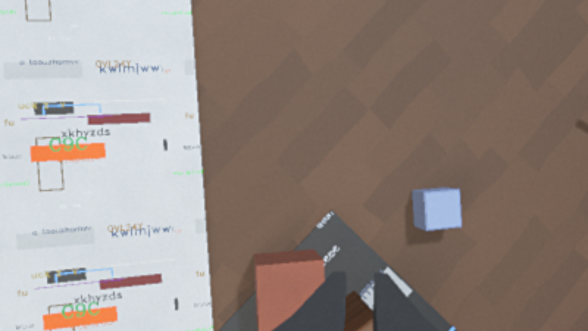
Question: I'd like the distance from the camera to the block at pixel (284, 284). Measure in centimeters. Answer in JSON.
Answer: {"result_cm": 23.3}

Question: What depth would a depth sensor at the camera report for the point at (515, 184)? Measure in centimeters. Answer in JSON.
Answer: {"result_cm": 27.8}

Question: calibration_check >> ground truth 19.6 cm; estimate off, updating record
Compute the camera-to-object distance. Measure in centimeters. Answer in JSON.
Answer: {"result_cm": 19.6}

